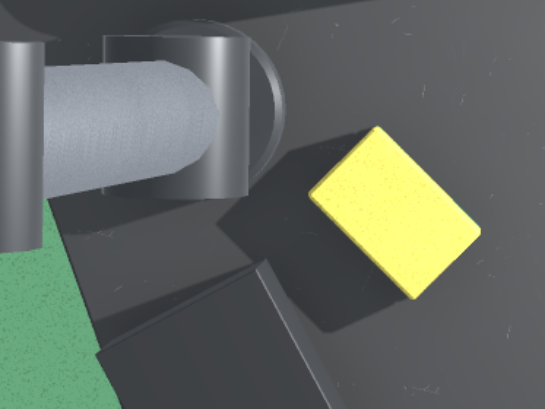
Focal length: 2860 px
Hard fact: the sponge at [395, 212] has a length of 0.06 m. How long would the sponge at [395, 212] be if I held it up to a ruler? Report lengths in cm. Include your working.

Physical size ≈ 6.0 cm (as stated)
There's nothing to calculate: the length is 6.0 cm.
